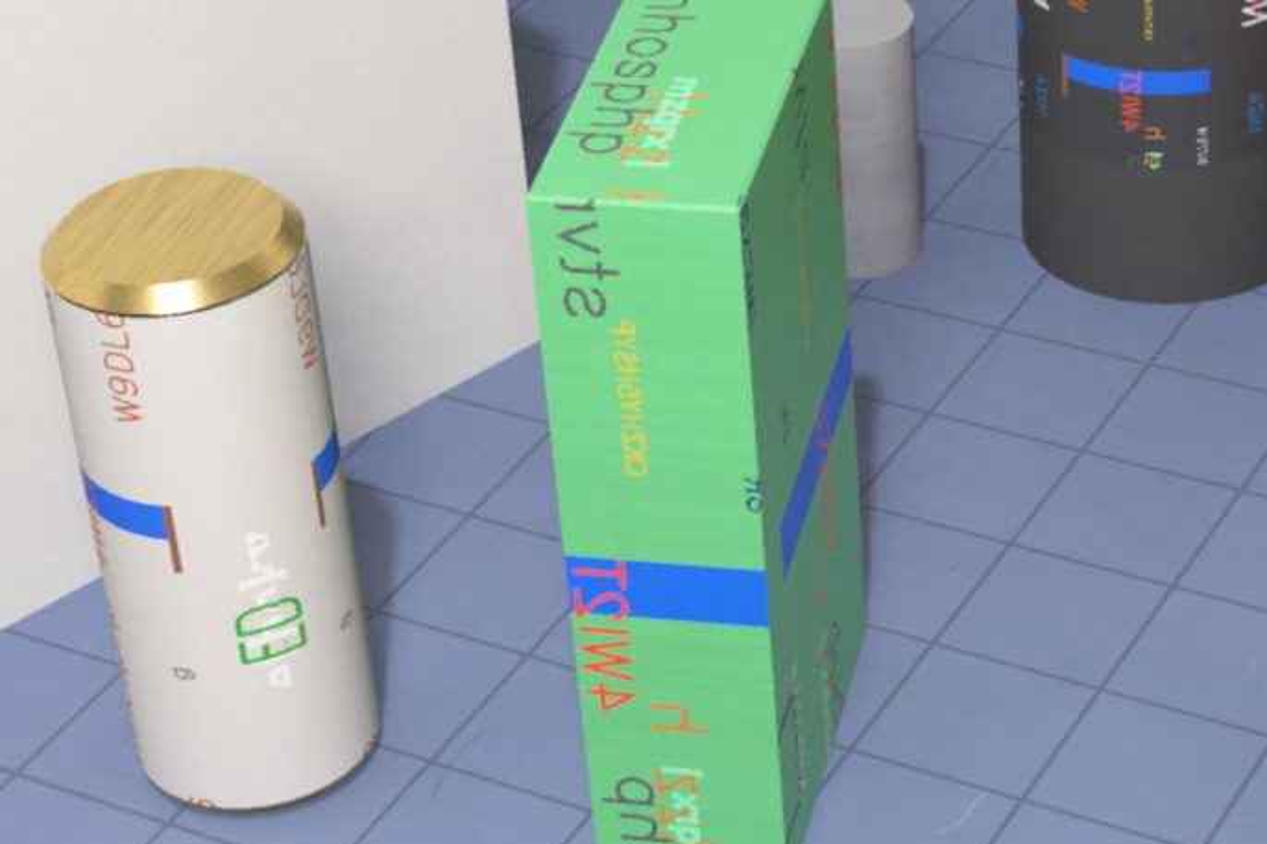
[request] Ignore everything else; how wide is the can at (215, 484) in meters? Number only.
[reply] 0.052
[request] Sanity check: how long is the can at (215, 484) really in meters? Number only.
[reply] 0.139
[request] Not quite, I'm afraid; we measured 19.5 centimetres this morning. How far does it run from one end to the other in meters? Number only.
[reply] 0.195
